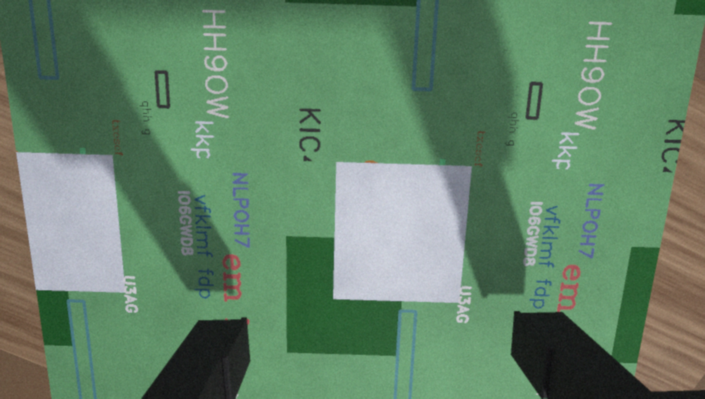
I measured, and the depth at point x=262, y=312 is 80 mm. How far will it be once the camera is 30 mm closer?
That comes to 50 mm.
